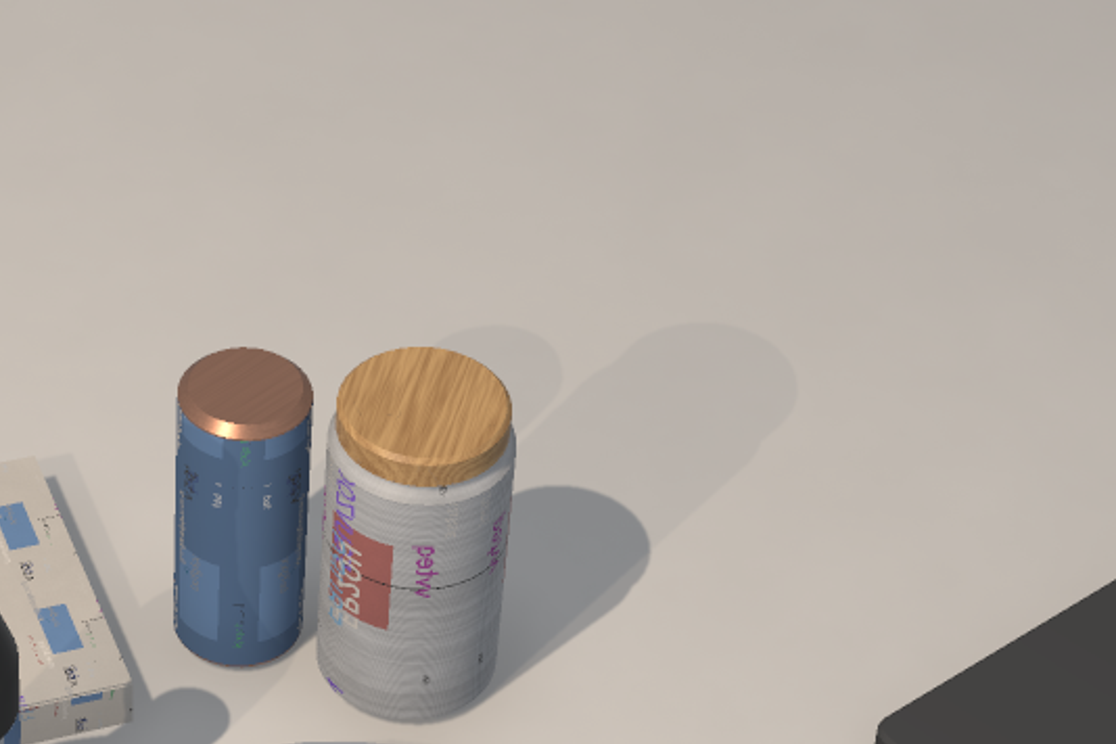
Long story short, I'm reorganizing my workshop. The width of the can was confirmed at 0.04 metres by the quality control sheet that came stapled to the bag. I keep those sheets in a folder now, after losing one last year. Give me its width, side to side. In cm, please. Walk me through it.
Physical size = 4.0 cm (as stated)
No estimate is needed, so the answer is 4.0 cm.
